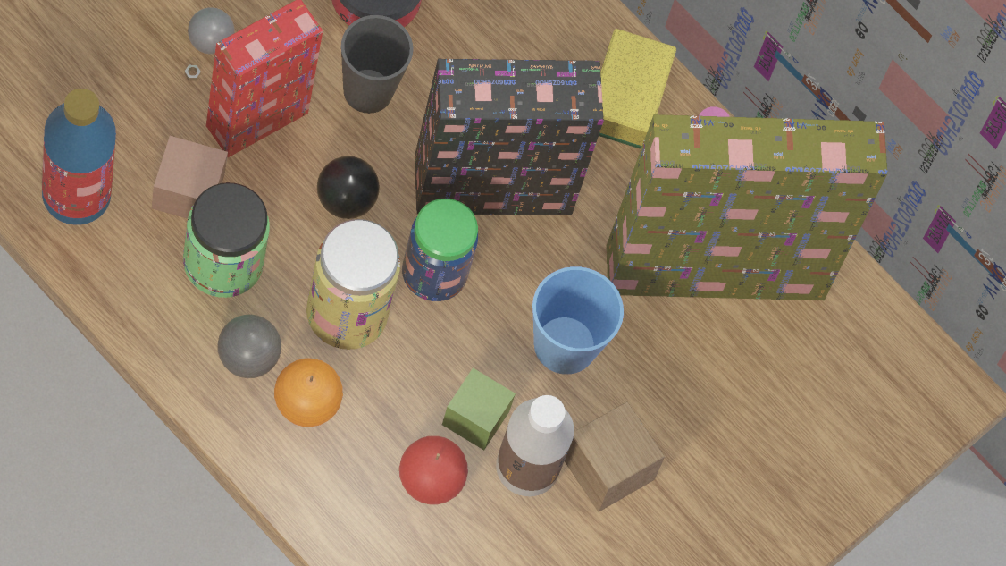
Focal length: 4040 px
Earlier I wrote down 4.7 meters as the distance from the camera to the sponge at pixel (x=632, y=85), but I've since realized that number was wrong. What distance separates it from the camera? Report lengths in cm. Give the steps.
Physical size ≈ 5.7 cm
Edges: (601, 80), (661, 99)
Apparent size = √((661 − 601)² + (99 − 80)²) = 63 px
Distance = focal length × physical size ÷ apparent size = 4040 × 5.7 ÷ 63 = 365.5 cm
